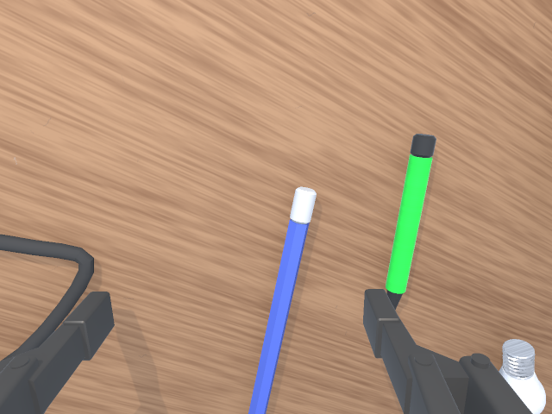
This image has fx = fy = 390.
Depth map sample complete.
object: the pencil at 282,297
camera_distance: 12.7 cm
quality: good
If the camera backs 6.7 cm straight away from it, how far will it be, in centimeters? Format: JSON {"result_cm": 19.4}
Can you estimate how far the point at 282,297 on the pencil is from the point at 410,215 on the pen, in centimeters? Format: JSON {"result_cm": 4.9}
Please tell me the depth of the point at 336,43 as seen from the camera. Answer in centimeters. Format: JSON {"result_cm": 11.2}
